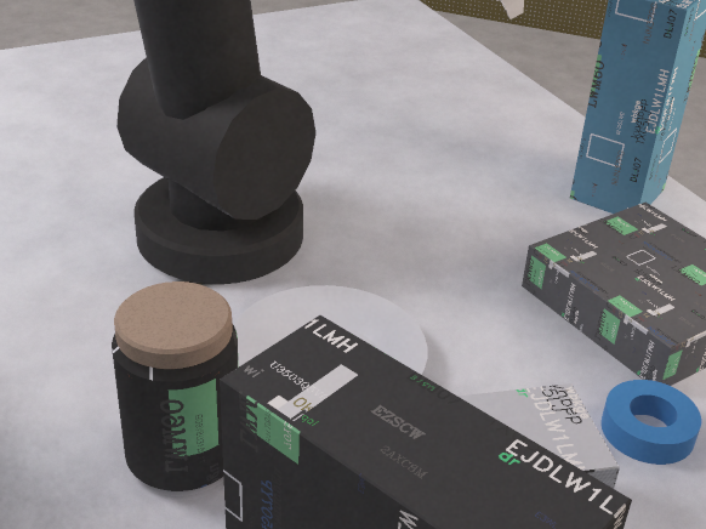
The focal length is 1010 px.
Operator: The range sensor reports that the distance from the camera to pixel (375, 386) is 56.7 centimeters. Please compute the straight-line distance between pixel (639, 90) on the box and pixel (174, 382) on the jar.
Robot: 67.8 centimeters
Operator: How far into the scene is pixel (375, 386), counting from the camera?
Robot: 56.7 centimeters
